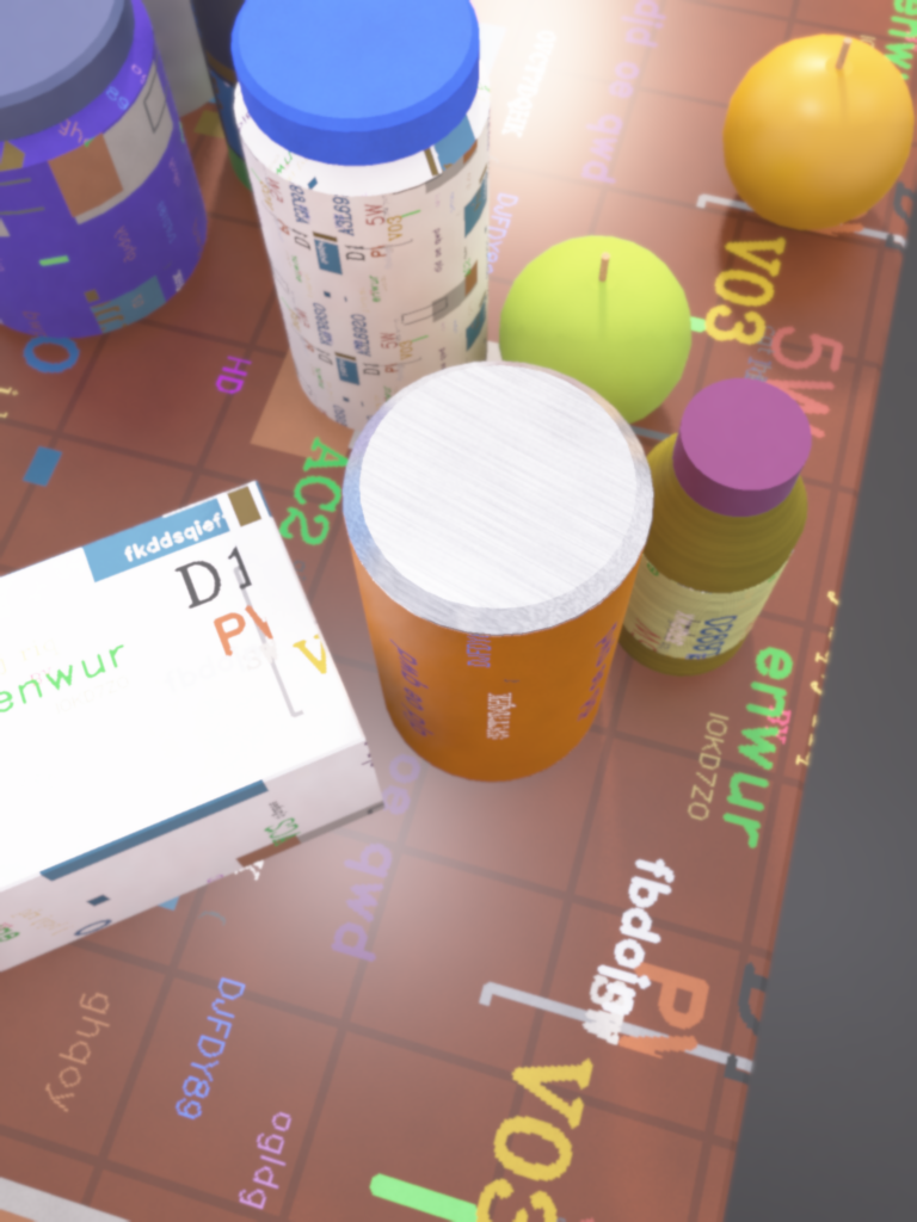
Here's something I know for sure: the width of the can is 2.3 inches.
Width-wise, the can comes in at 2.3 inches.
